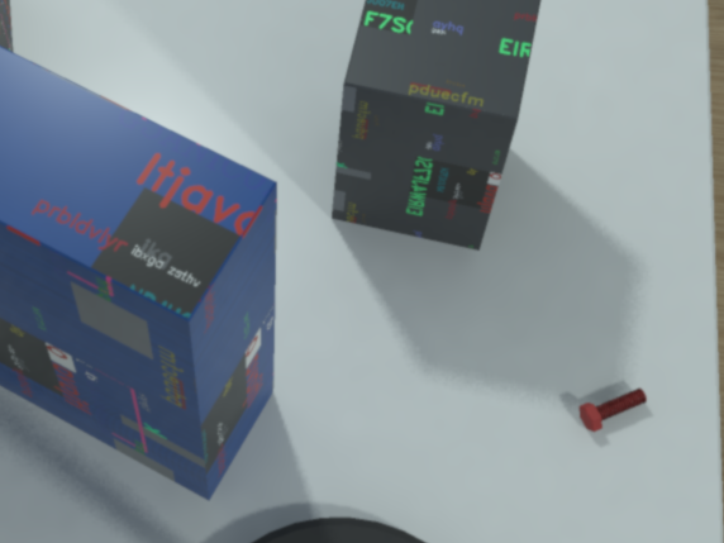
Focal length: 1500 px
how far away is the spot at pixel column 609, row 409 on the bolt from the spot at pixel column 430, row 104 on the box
My estimate is 17.9 cm.
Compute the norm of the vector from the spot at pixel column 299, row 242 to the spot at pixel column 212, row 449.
Close to 14.9 cm.
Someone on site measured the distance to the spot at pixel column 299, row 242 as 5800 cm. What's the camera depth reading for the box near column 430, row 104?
Maybe 65.3 cm.
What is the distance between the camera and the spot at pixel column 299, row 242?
About 76.4 cm, going by the photo. Is 5800 cm a typo?
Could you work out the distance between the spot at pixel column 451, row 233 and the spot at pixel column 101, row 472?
Just about 20.9 cm.
